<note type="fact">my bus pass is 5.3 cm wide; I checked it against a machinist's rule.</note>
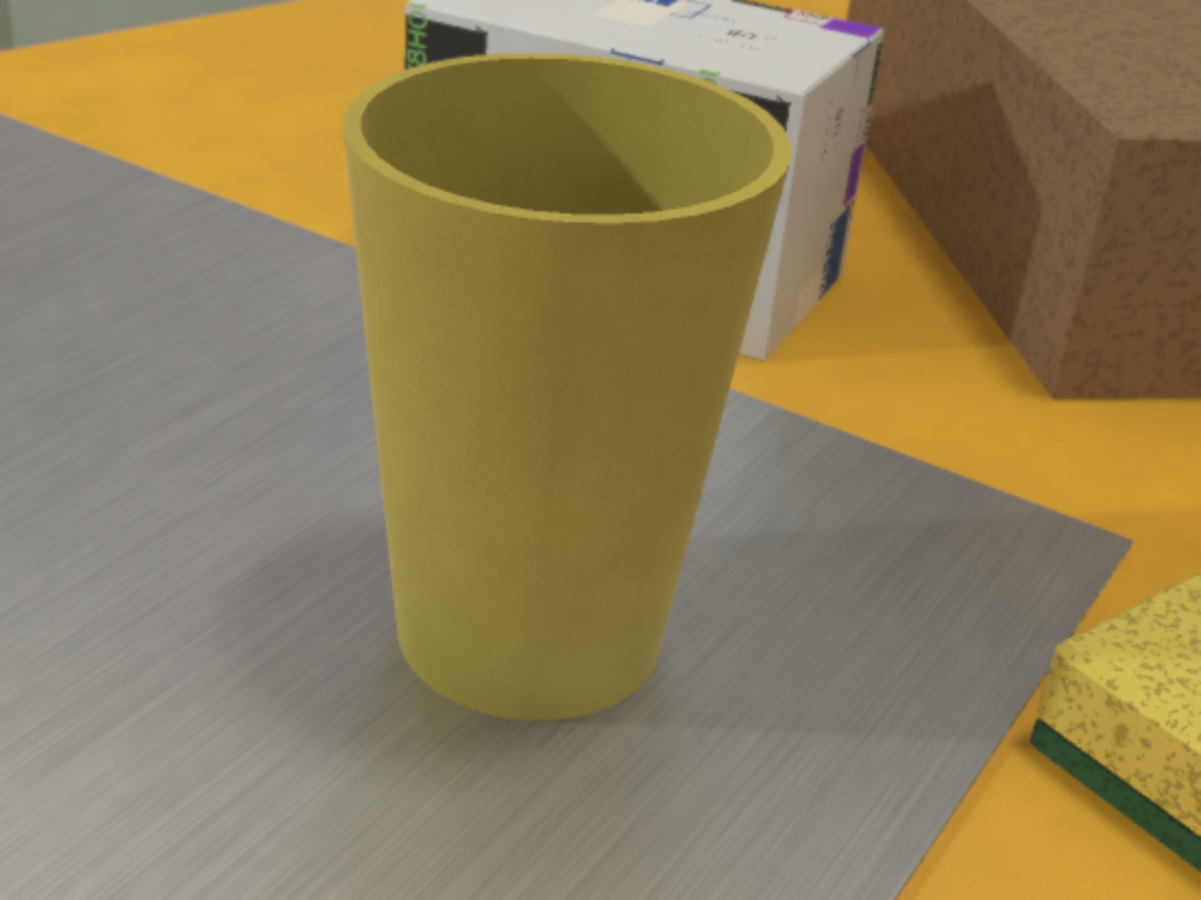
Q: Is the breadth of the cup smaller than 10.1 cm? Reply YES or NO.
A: YES.
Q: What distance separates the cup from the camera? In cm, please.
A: 26.4 cm.
